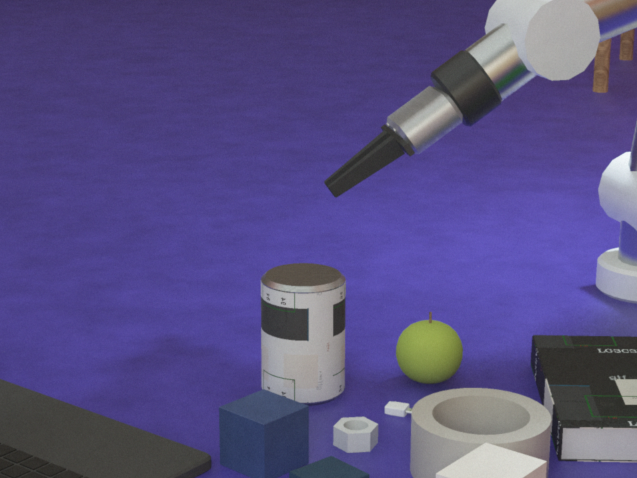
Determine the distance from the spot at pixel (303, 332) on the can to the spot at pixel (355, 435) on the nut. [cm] 11.4 cm
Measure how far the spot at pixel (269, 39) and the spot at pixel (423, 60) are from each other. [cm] 43.3 cm
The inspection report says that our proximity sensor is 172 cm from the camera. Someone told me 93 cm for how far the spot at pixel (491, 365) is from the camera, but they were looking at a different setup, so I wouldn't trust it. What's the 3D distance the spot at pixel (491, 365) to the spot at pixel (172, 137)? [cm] 105.2 cm
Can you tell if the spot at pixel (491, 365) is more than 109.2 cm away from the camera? yes
